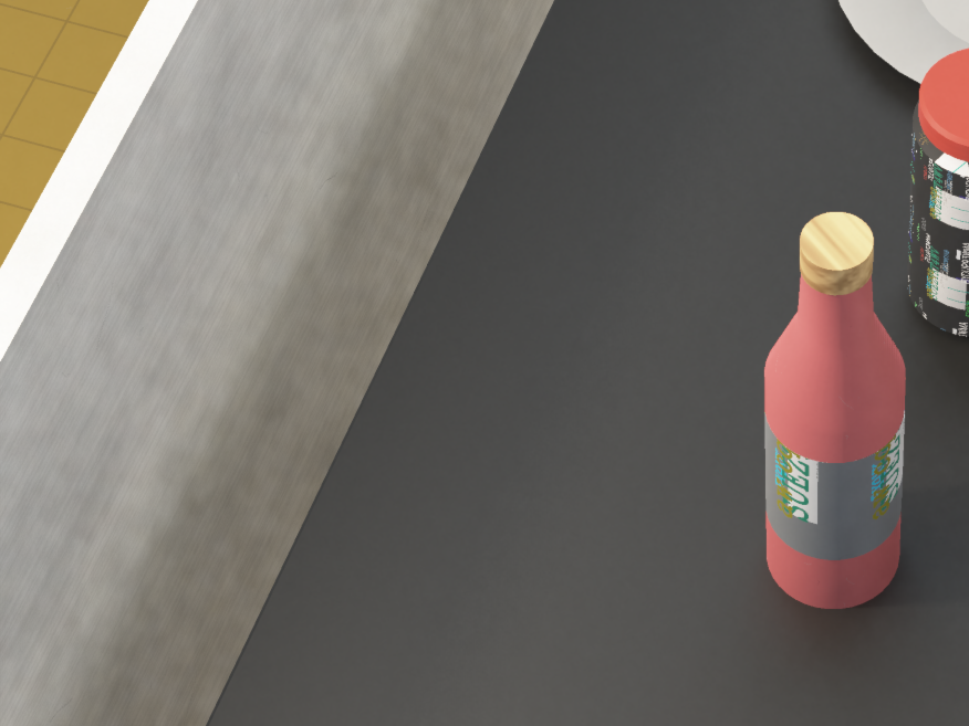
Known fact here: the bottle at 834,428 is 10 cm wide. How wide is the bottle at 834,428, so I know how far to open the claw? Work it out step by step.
Physical size = 10.0 cm (as stated)
No estimate is needed, so the answer is 10.0 cm.
